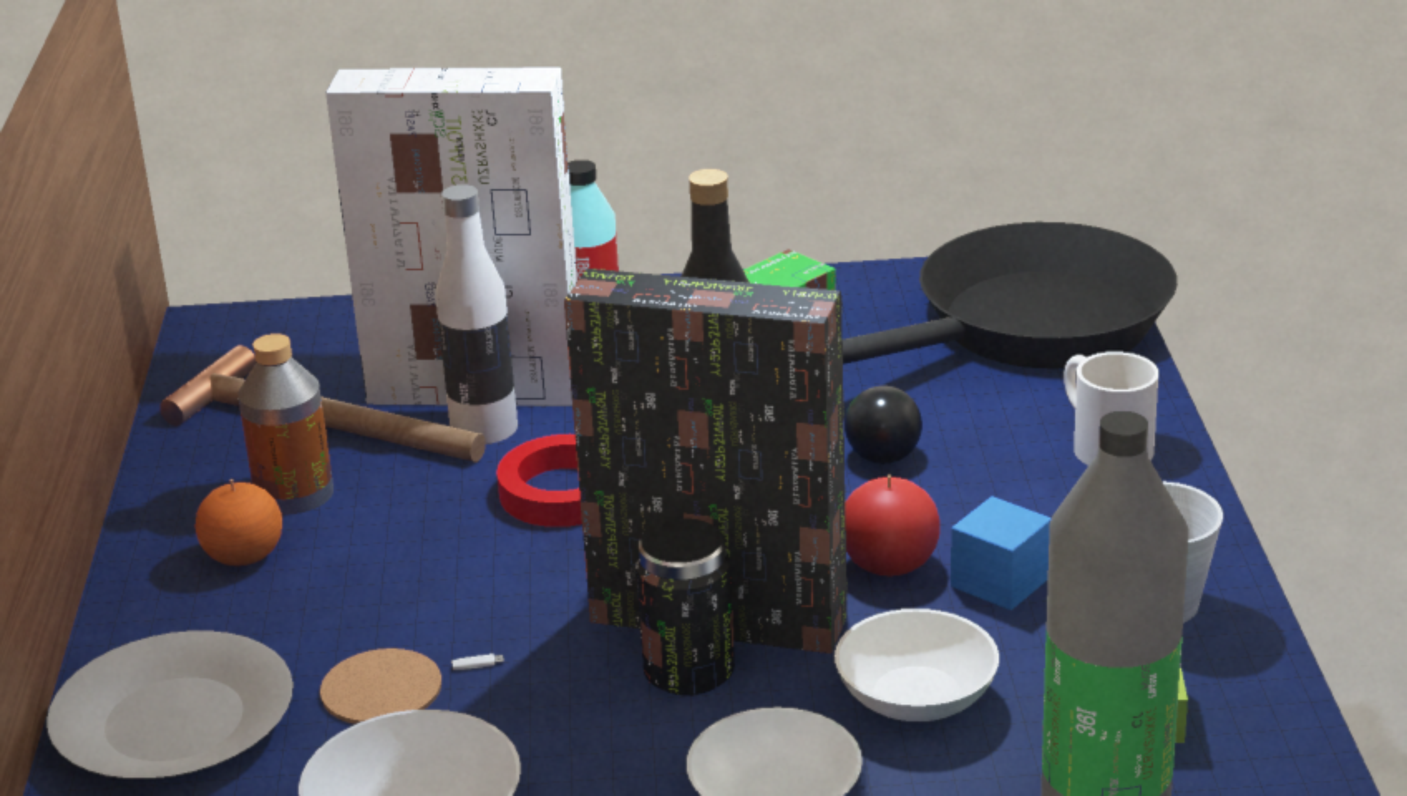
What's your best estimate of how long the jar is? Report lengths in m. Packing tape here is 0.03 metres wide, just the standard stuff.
0.13 metres
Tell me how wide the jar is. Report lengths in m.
0.07 metres
